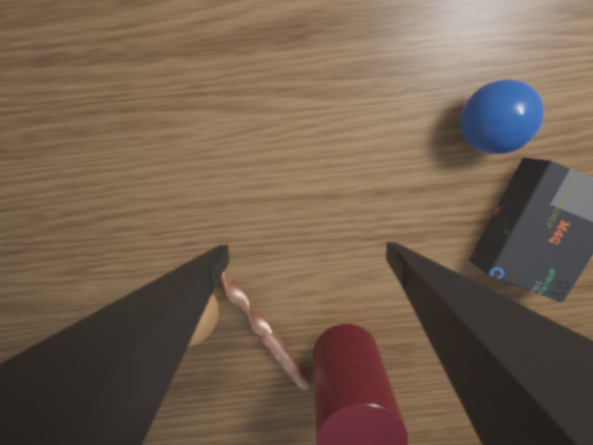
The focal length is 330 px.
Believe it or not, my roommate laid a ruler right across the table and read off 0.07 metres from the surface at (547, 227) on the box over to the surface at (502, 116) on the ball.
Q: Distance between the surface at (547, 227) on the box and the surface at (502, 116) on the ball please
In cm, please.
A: 7
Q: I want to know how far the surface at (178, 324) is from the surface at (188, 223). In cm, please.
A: 14.1
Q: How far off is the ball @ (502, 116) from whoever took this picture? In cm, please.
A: 15.3
